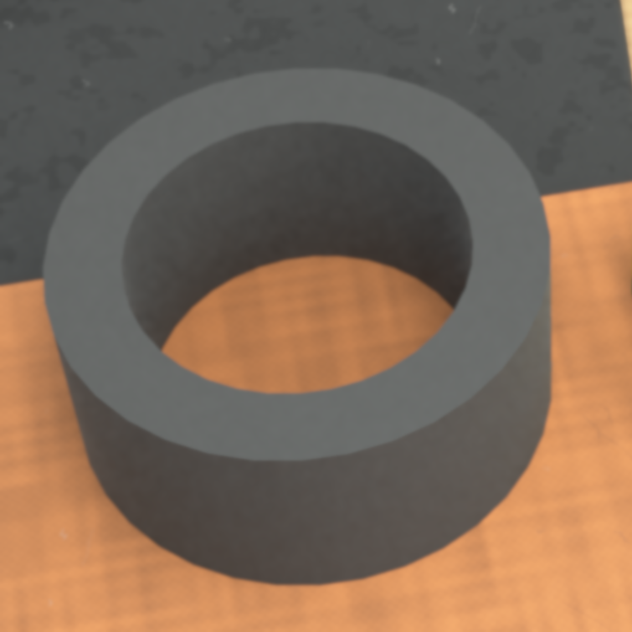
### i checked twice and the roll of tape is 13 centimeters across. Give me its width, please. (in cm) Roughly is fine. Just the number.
13

